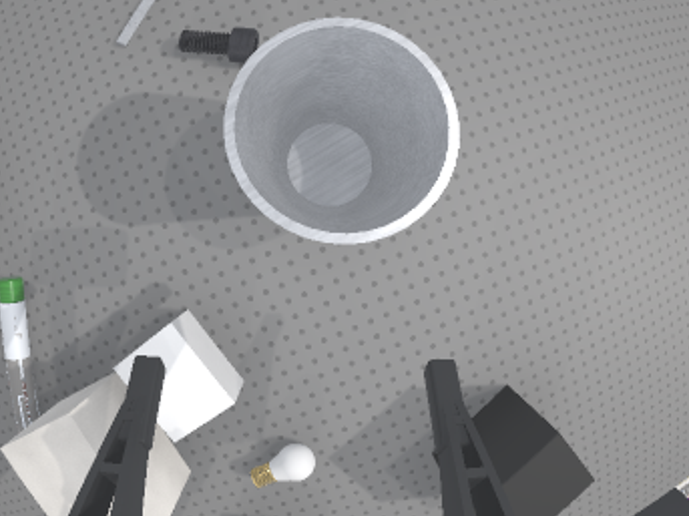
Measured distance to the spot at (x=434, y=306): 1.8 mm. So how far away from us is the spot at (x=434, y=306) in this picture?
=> That 1.8 mm doesn't fit this picture. I'd estimate 226 mm.
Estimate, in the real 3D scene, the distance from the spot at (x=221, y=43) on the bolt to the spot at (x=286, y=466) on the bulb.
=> roughly 215 mm
